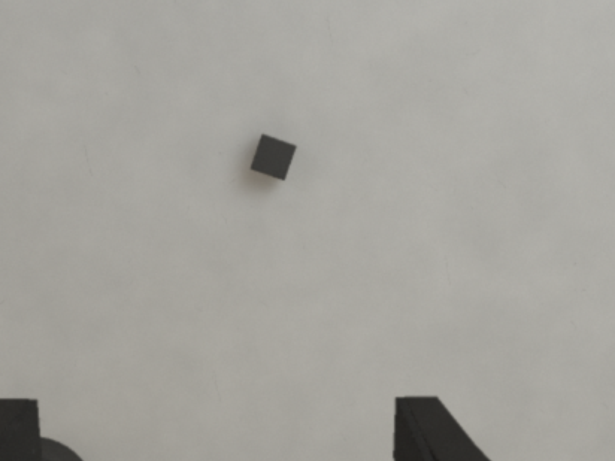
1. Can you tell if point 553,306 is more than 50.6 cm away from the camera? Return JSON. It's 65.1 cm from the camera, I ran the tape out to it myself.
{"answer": true}
